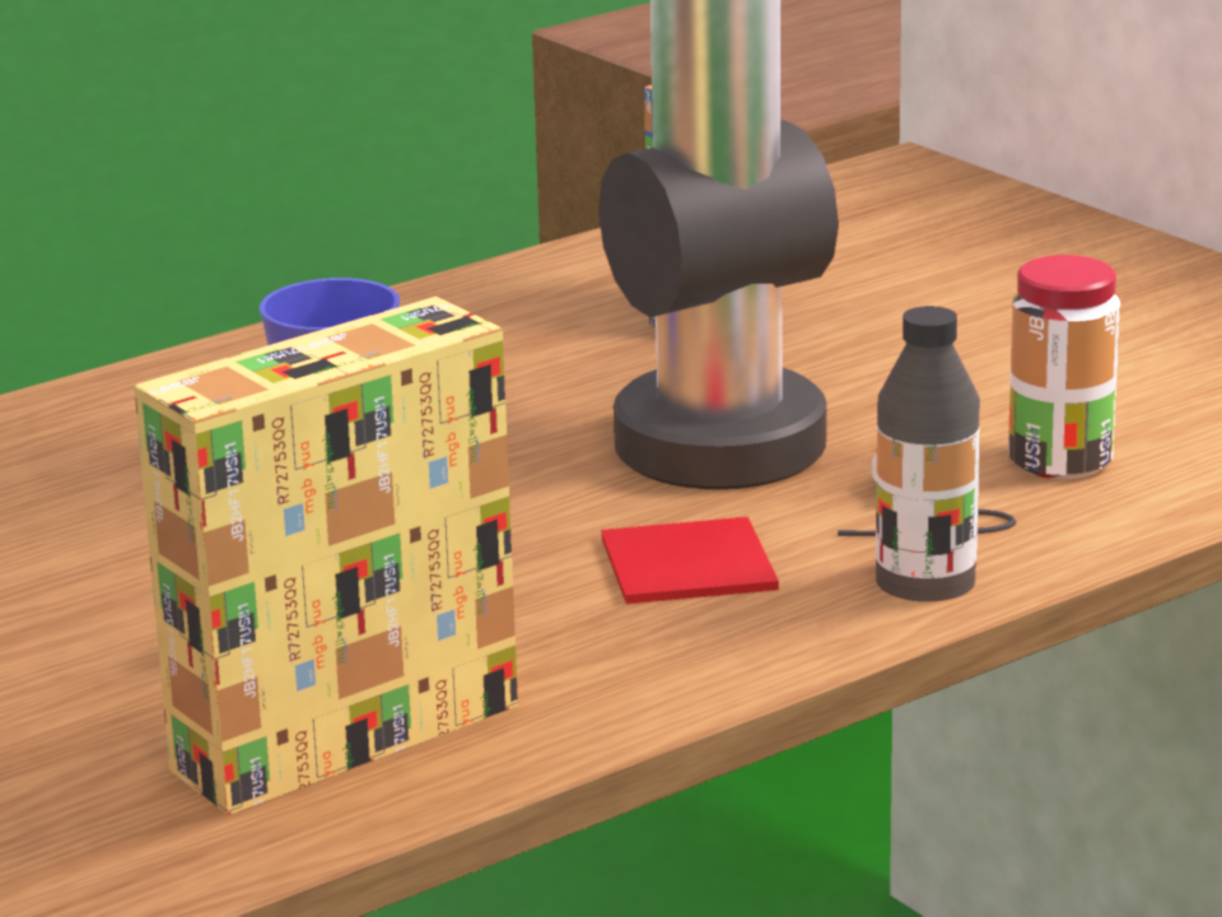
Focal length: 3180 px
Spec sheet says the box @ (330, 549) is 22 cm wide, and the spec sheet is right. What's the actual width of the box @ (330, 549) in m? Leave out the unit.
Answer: 0.22
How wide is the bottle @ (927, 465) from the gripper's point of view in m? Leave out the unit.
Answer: 0.06
